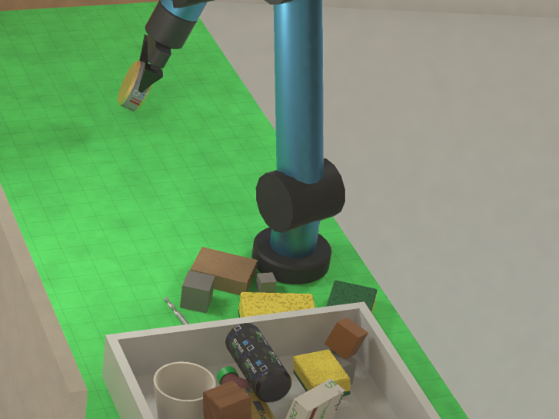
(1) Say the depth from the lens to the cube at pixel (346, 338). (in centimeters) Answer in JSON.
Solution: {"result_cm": 254}
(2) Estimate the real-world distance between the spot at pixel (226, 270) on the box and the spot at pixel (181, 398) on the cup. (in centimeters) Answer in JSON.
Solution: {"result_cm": 32}
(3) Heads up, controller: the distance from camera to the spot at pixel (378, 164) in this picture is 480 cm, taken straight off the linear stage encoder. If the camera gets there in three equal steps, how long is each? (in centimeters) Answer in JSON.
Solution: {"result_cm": 160}
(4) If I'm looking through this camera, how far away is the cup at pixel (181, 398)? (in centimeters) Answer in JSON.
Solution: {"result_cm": 248}
